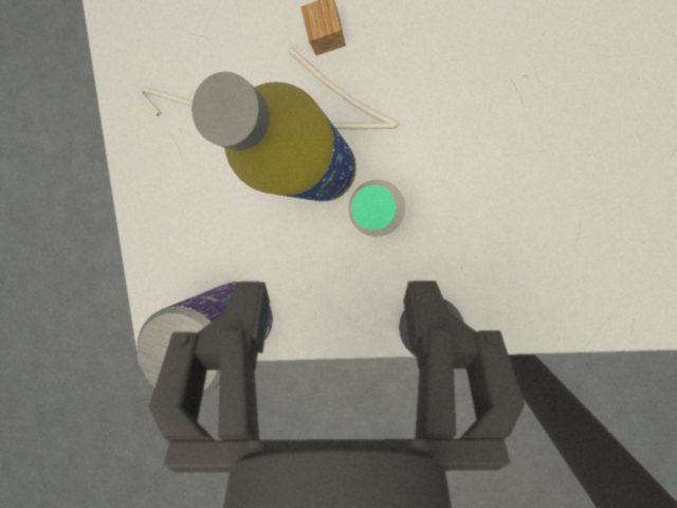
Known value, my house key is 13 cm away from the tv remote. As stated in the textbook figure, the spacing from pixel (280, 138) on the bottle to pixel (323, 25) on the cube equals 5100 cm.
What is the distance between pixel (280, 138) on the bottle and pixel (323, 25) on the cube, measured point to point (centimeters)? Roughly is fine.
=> 5100 cm can't be right. It looks like about 19 cm.
